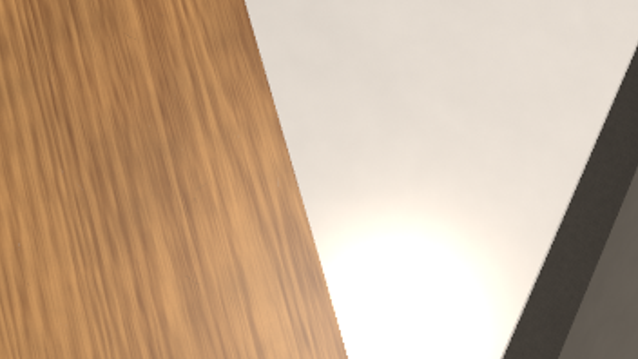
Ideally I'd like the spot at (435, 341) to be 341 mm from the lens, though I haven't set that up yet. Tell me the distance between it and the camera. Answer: 505 mm.
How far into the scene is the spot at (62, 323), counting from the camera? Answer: 475 mm.
